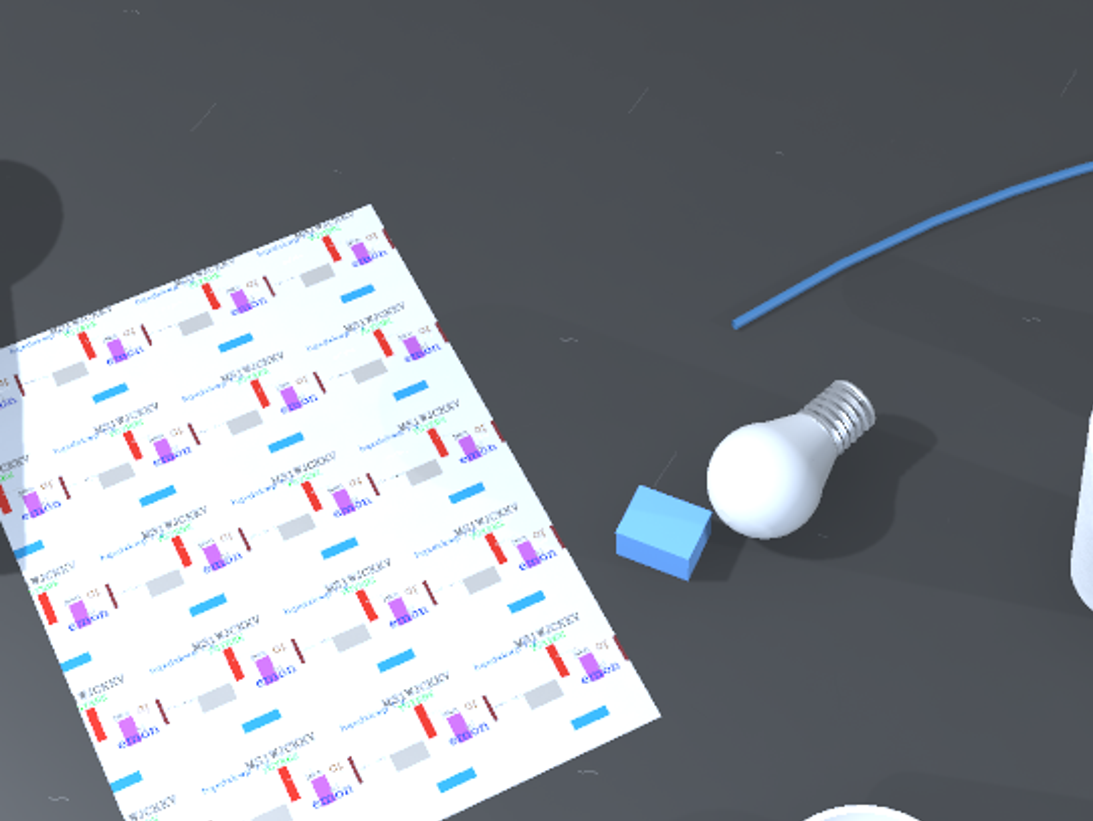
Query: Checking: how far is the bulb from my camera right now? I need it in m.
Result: 0.871 m
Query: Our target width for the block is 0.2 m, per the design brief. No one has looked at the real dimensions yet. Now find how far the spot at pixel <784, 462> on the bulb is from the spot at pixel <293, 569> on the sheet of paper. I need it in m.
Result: 0.213 m
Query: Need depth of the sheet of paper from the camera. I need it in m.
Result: 0.898 m
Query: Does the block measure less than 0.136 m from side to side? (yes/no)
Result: yes
